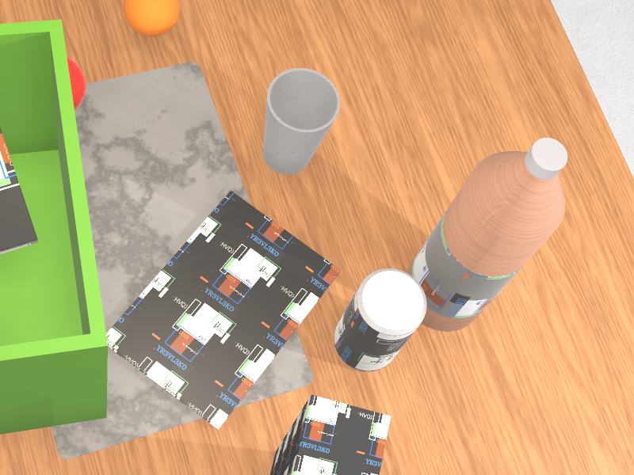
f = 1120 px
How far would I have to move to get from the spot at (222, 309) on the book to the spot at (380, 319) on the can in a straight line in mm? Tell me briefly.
approx 180 mm
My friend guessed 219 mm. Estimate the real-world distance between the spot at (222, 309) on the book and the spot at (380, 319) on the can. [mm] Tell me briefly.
It comes to 180 mm.
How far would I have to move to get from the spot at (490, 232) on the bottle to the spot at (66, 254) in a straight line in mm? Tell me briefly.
Roughly 430 mm in a straight line.
